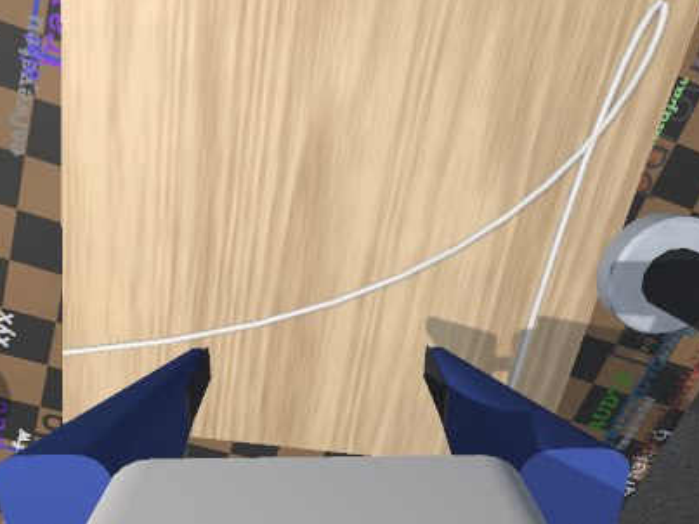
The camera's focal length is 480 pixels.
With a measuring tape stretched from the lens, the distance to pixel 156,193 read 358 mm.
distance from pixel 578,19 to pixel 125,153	341 mm
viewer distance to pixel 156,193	358 mm
